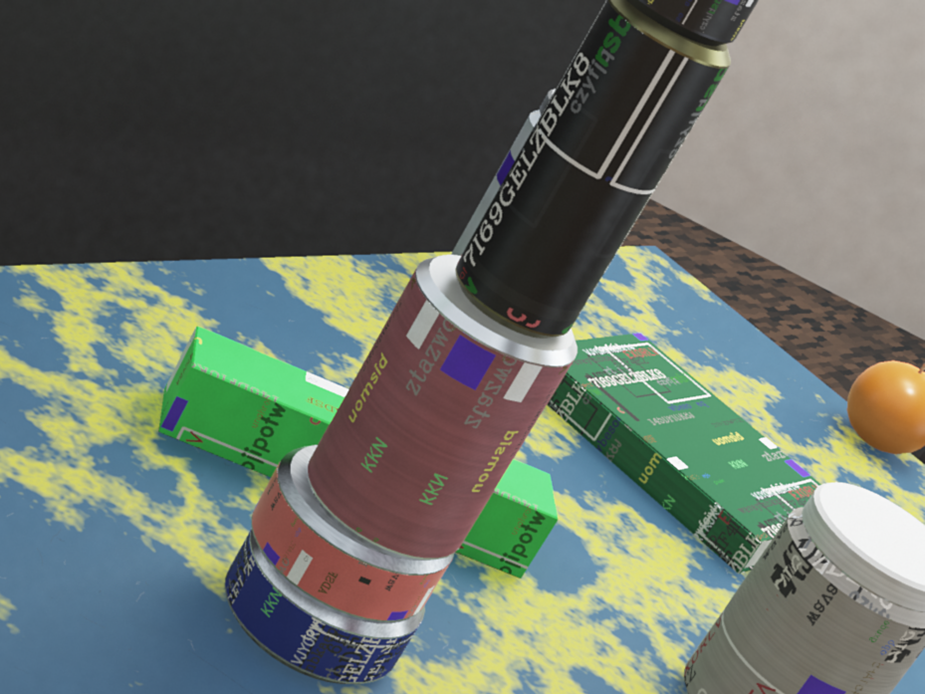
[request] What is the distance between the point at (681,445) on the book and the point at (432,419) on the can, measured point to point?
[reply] From the point at (681,445) on the book to the point at (432,419) on the can it is 424 mm.
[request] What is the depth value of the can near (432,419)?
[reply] Measured from the camera, the can near (432,419) is 806 mm away.
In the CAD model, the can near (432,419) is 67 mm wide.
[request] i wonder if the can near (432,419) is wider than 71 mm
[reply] No
